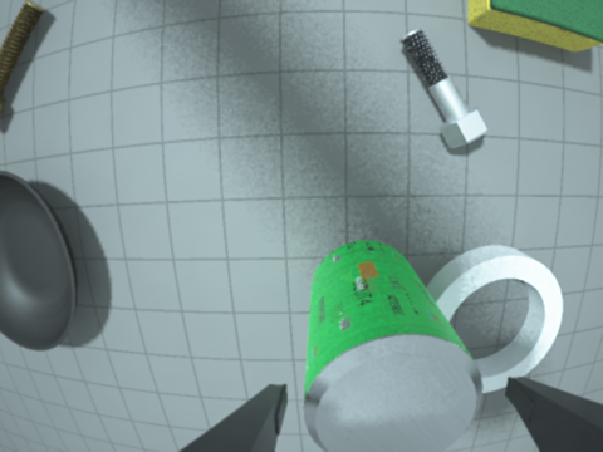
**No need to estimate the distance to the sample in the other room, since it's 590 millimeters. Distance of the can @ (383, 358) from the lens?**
106 millimeters

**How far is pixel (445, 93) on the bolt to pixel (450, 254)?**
102 millimeters

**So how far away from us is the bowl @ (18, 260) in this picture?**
239 millimeters

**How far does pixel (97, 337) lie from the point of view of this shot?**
253 millimeters

